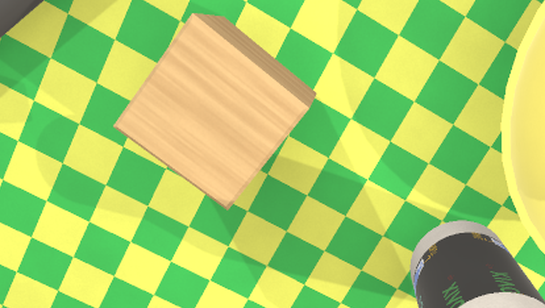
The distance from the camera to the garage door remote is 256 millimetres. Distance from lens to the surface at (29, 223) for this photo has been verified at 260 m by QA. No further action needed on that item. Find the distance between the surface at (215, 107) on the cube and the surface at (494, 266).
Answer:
Around 112 millimetres.
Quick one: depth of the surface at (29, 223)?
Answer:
I think there's been a mix-up: it looks like 255 millimetres, not 260 m.
